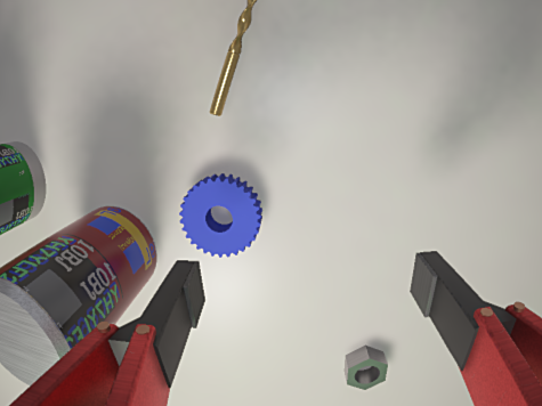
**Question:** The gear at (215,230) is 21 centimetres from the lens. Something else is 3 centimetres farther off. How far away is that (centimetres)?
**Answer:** 24

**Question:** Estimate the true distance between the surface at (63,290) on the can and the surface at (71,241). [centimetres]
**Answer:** 3.8

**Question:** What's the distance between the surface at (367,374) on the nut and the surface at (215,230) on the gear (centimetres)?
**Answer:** 17.4

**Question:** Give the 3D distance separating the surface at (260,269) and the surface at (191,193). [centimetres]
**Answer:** 7.3

